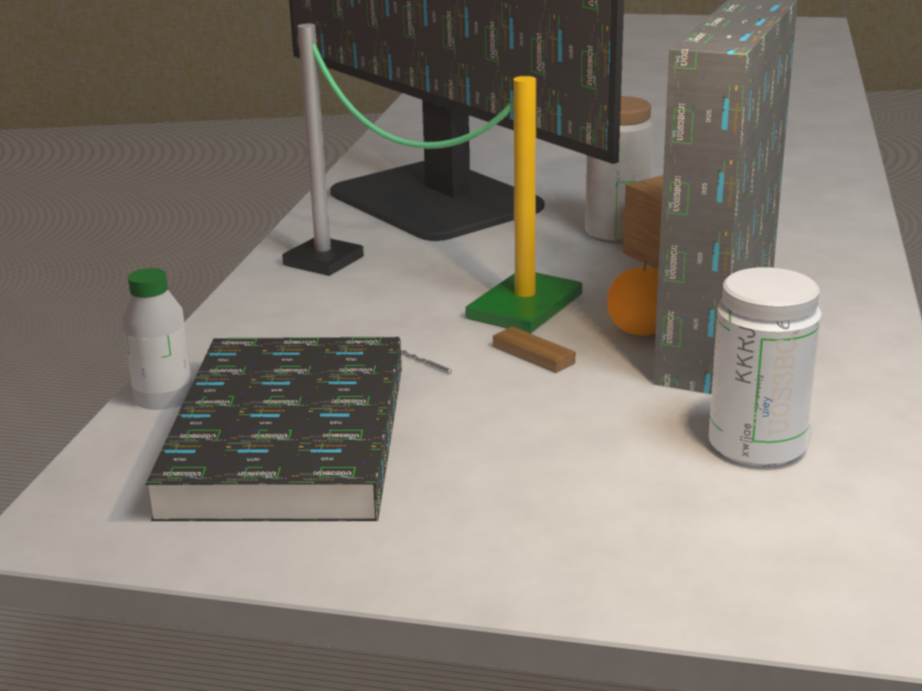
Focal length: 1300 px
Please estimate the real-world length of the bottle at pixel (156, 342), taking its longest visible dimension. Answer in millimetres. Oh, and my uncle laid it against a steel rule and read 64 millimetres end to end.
The answer is 64 millimetres.
